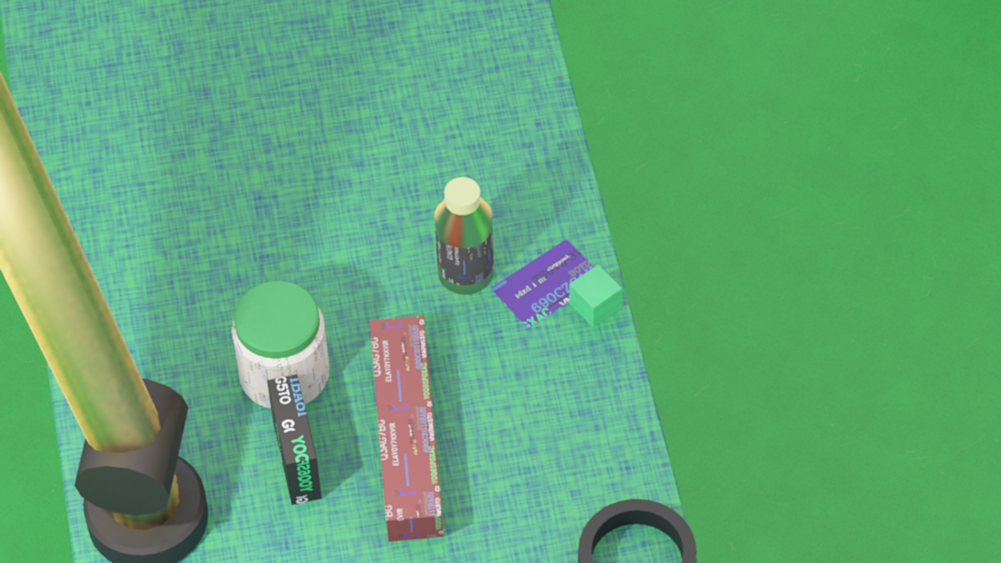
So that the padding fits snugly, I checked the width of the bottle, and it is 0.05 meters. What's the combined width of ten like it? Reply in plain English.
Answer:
That comes to 0.5 meters.
